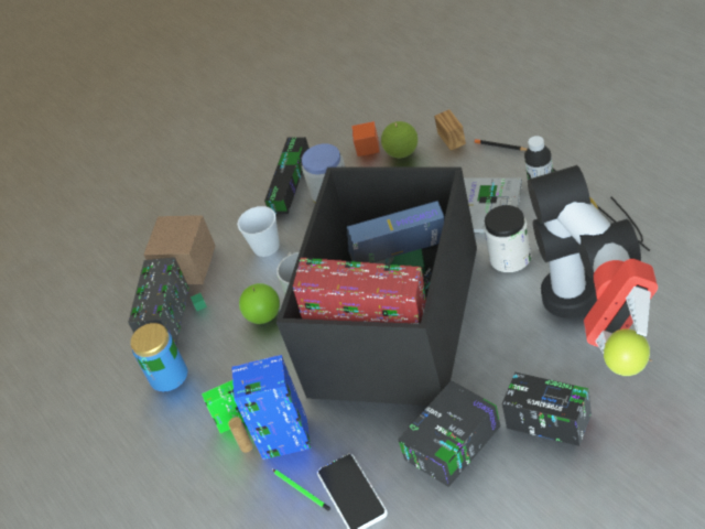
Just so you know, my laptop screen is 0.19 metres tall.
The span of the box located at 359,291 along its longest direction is 0.22 metres.
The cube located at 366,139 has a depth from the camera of 2.54 metres.
